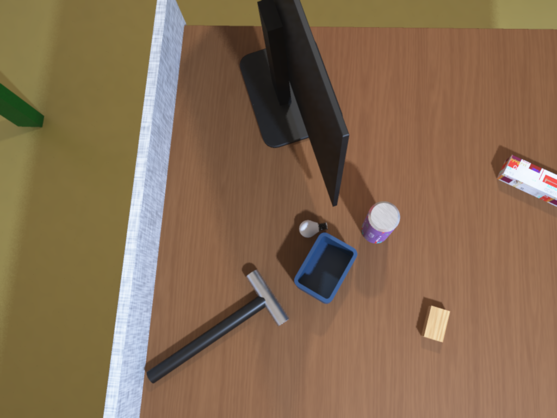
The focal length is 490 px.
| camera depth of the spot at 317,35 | 105.9 centimetres |
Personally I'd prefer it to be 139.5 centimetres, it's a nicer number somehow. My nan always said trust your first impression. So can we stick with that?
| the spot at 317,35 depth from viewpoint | 105.9 centimetres |
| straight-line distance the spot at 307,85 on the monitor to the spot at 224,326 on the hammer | 46.7 centimetres |
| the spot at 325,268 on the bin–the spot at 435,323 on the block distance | 22.1 centimetres |
